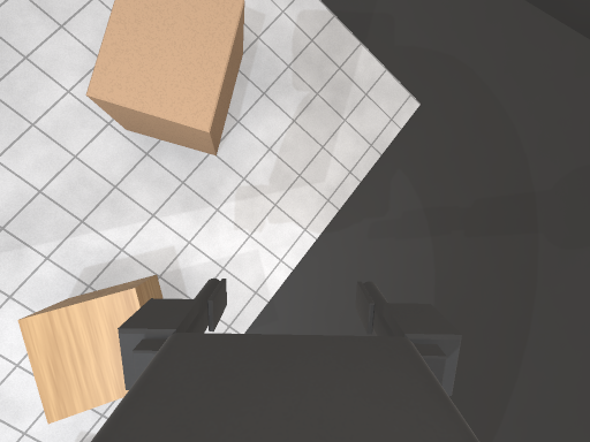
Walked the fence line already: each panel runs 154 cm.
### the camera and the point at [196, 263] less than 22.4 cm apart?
yep

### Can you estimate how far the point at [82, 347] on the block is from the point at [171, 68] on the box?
15.3 cm

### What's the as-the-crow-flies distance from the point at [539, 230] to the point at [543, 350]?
11.8 cm

